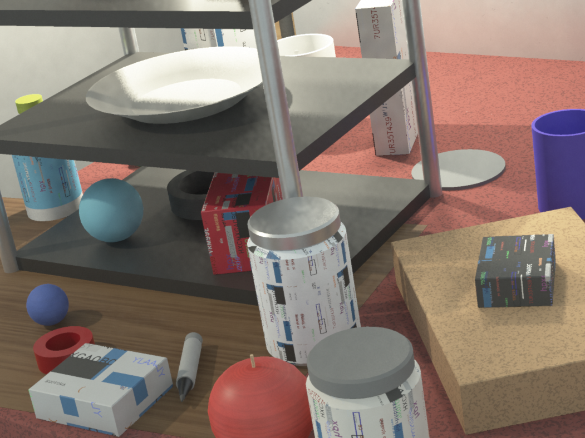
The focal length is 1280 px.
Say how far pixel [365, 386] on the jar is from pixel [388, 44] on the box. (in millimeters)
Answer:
658 millimetres
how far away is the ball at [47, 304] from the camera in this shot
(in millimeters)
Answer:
1203 millimetres
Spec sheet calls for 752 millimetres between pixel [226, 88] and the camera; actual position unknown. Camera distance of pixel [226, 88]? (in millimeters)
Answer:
1304 millimetres
